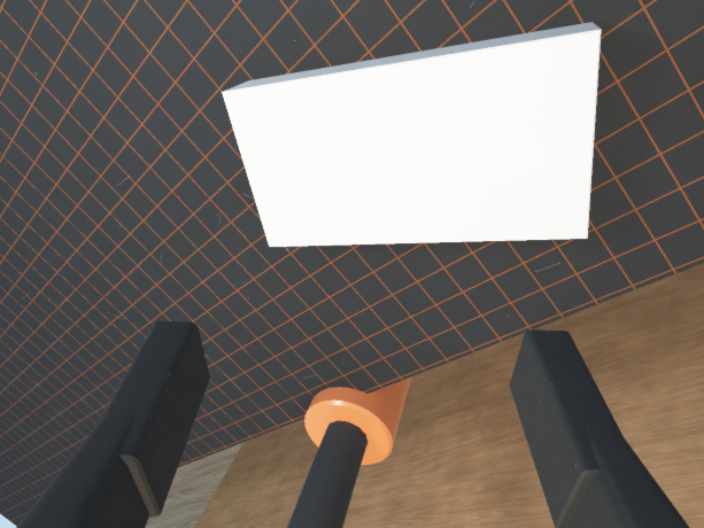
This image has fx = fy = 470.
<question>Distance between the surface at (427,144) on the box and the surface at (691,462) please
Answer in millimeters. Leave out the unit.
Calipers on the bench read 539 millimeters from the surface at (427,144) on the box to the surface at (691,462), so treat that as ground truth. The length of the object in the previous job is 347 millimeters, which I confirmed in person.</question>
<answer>539</answer>
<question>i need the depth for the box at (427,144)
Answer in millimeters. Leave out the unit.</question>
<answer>266</answer>
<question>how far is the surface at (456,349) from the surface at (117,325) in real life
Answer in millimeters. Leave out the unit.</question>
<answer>359</answer>
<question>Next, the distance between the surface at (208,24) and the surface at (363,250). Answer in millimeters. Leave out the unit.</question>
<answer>187</answer>
